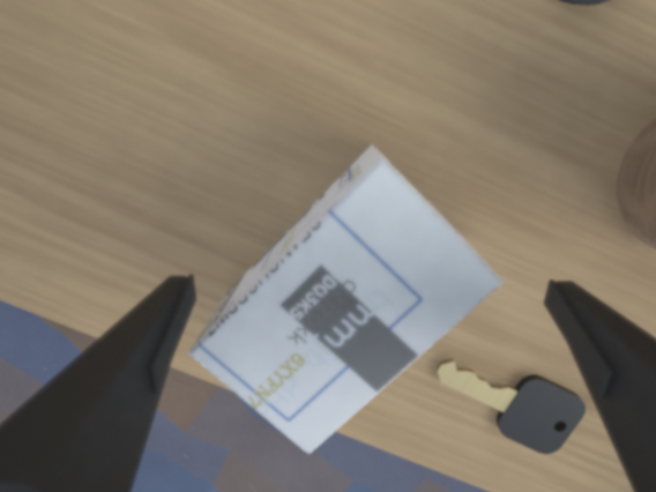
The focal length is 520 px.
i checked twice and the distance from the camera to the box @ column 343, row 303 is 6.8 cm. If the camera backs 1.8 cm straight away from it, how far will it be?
8.6 cm
